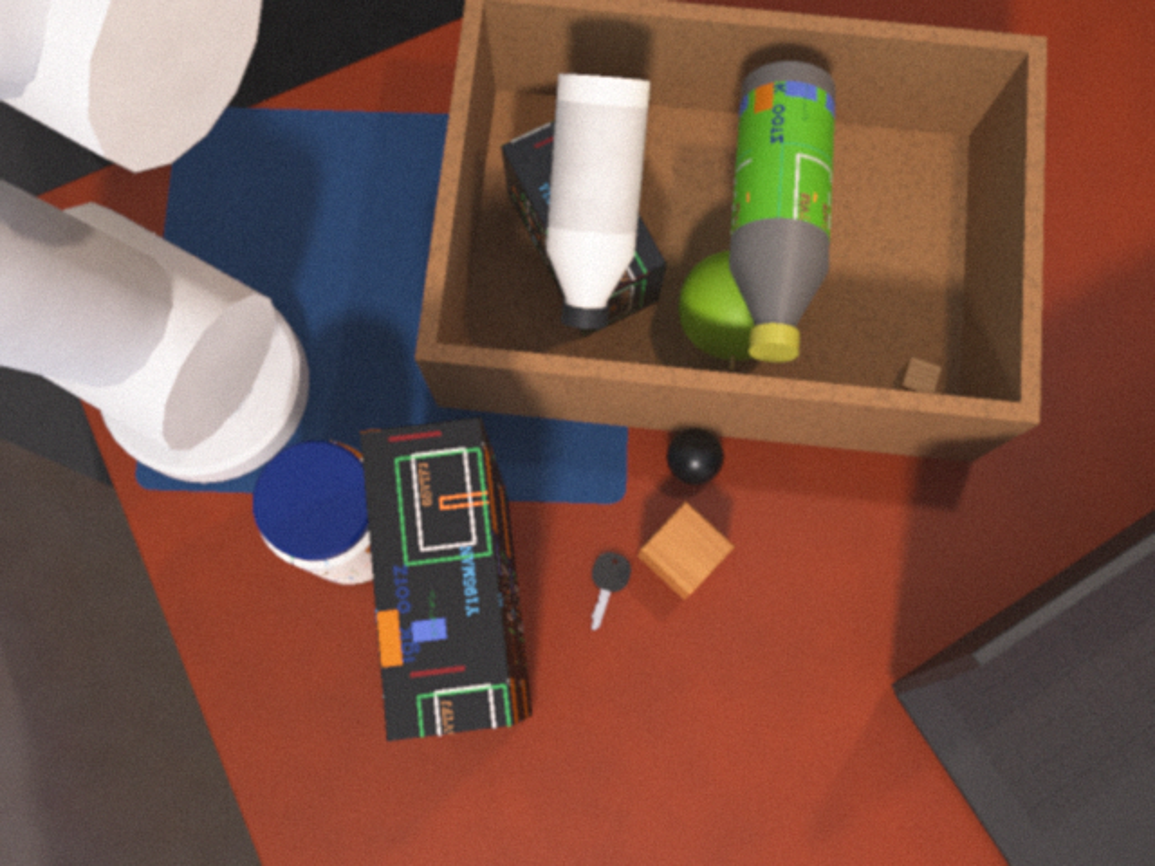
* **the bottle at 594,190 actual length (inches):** 6
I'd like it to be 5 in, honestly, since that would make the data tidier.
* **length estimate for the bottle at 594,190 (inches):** 6
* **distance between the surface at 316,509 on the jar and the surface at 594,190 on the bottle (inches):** 10
